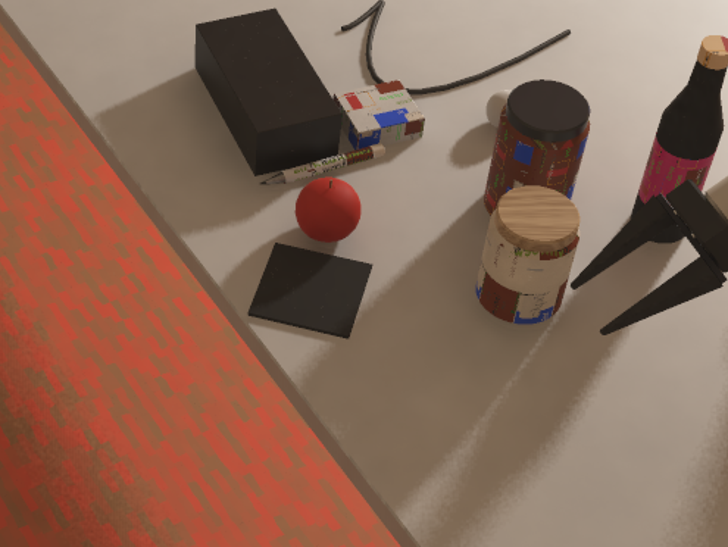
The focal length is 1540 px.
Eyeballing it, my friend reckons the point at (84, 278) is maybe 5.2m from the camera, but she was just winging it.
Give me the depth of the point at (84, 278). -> 2.69m
